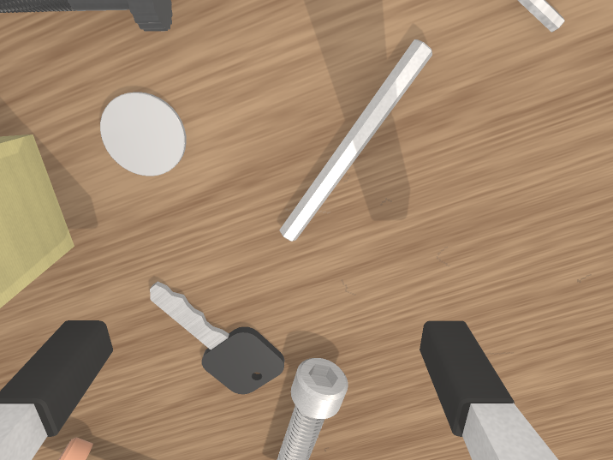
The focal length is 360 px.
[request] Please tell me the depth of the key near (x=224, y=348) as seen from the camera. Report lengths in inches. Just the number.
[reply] 5.1
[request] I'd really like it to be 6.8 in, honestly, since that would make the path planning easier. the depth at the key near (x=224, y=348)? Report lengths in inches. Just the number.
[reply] 5.1
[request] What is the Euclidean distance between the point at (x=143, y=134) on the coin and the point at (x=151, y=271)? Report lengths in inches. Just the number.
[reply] 1.8
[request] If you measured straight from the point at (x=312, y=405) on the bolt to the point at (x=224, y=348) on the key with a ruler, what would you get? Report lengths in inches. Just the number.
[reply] 1.4
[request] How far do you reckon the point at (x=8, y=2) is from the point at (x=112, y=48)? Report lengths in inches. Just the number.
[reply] 0.8
